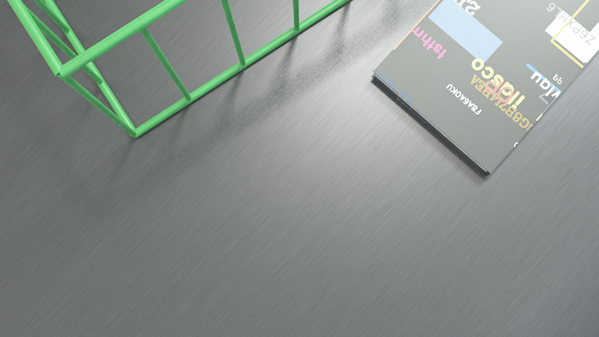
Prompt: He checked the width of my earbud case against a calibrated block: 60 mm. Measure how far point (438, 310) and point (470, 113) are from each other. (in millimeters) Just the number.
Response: 153

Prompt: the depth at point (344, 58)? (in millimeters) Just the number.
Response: 632

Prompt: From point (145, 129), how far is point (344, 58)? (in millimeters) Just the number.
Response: 167

